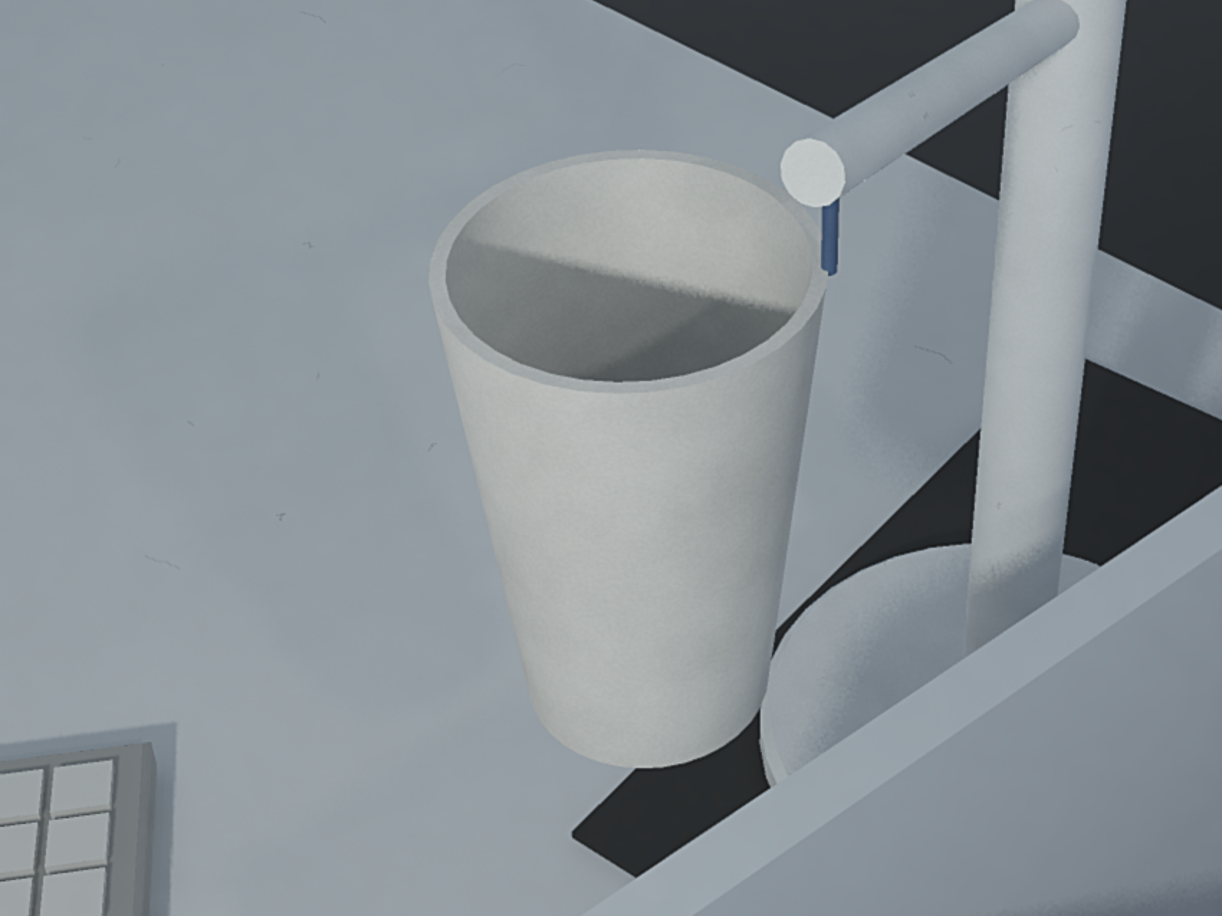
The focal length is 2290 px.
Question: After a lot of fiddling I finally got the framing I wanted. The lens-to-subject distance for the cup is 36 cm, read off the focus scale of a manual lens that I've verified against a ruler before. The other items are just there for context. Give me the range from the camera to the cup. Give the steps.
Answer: Depth = 36.0 cm (from the question)
No estimate is needed, so the answer is 36.0 cm.
